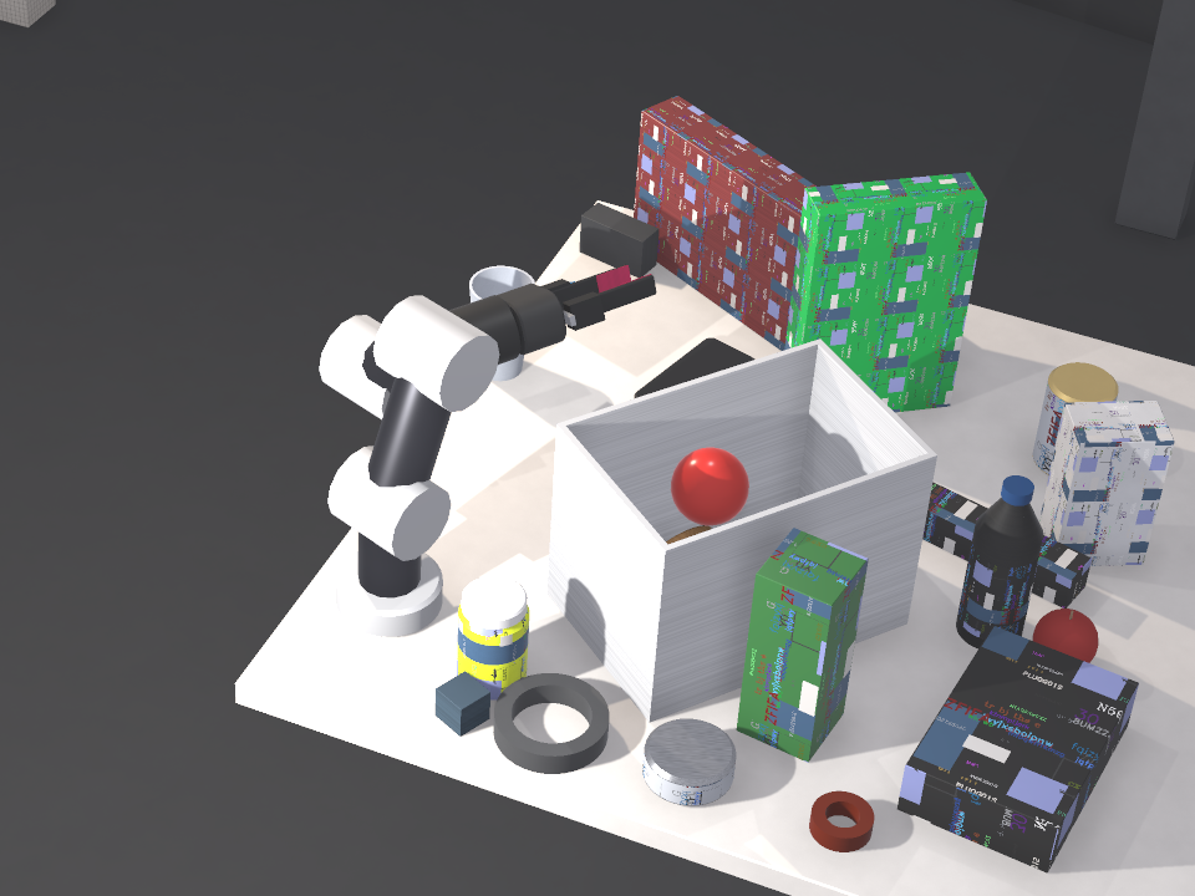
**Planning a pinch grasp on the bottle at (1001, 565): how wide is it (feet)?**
0.2

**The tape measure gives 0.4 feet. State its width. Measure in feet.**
0.4

